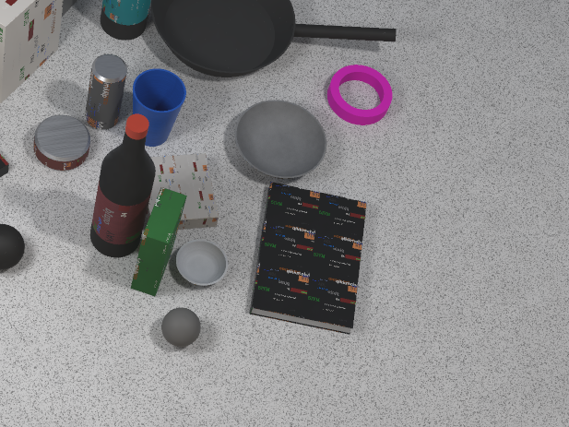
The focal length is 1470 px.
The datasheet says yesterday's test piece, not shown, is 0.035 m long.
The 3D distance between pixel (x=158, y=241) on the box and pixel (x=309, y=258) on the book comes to 0.3 m.
